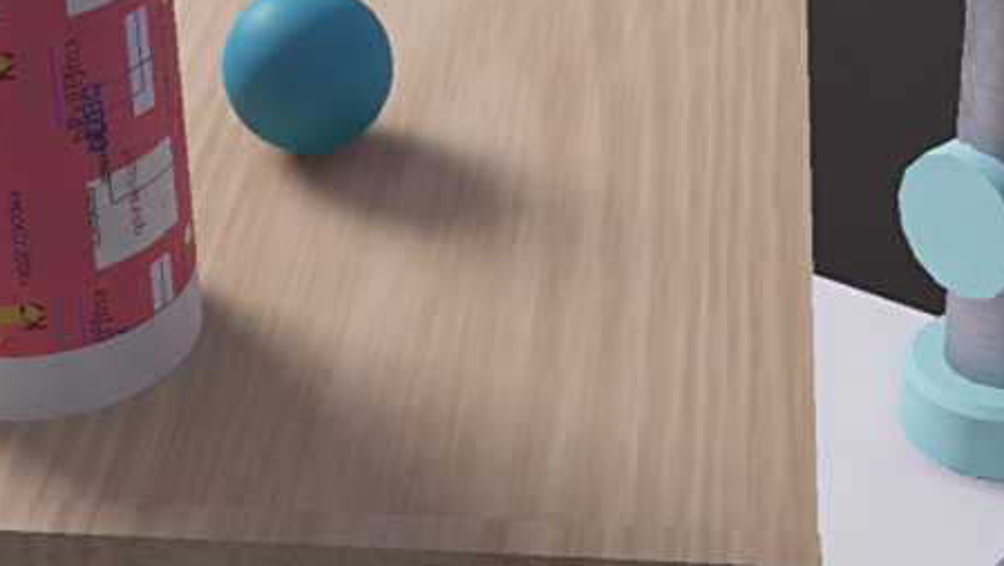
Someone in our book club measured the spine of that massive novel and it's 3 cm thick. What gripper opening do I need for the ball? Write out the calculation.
Distance: about 58.1 cm
Edges: (247, 7), (367, 127)
Apparent size = sqrt((367 - 247)^2 + (127 - 7)^2) = 170 px
Focal length: about 2560 px
Physical size = distance * apparent size / focal length = 58.1 * 170 / 2560 = 3.9 cm
